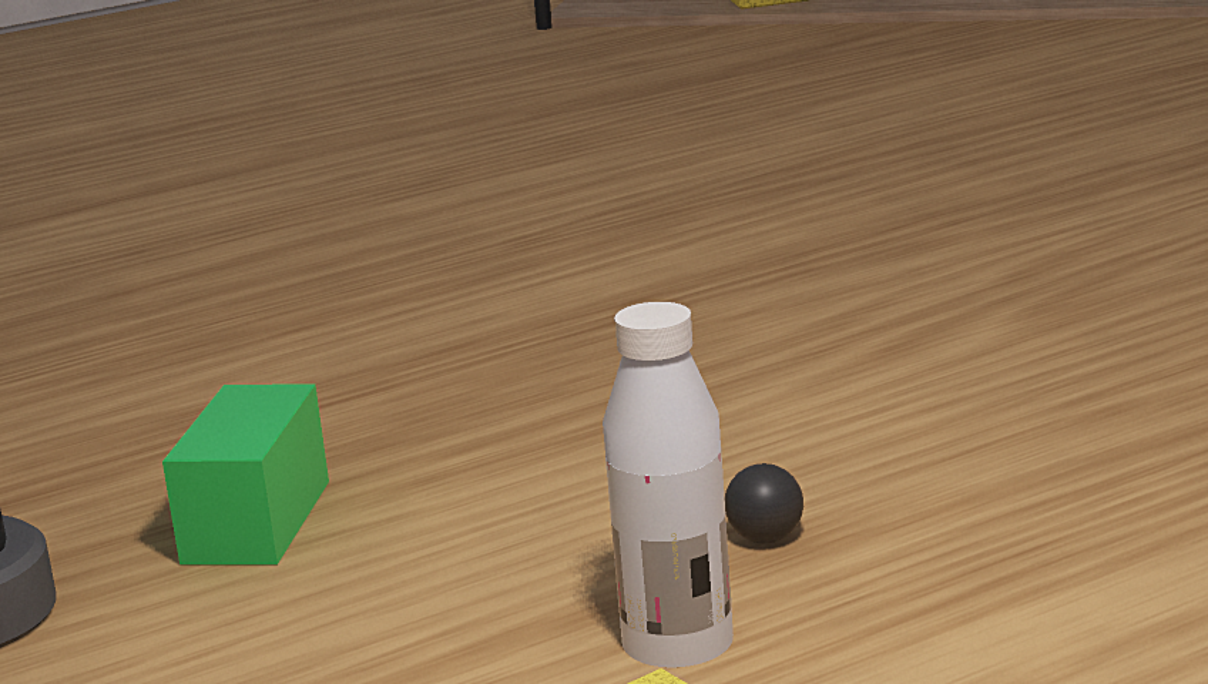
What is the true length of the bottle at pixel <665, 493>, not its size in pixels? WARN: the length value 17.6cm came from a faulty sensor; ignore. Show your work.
Distance from the camera ≈ 86.8 cm
Edge pixels: (652, 302), (678, 666)
Apparent size = sqrt((678 - 652)^2 + (666 - 302)^2) = 365 px
Focal length ≈ 2160 px
True size = distance from the camera * apparent size / focal length = 86.8 * 365 / 2160 = 14.7 cm
